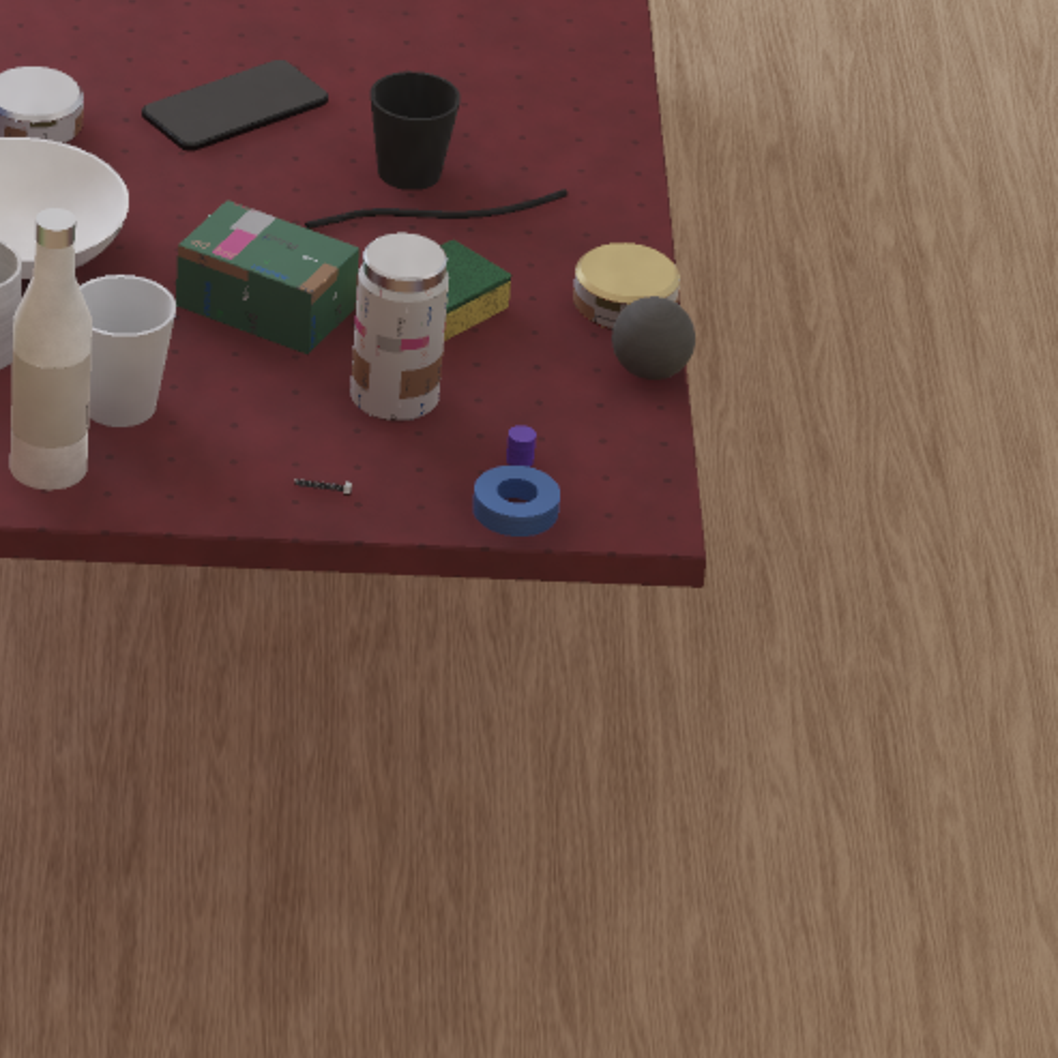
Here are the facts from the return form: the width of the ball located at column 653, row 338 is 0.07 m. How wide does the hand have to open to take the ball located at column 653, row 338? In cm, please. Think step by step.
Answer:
True span ≈ 7.0 cm (your figure)
No estimate is needed, so the answer is 7.0 cm.
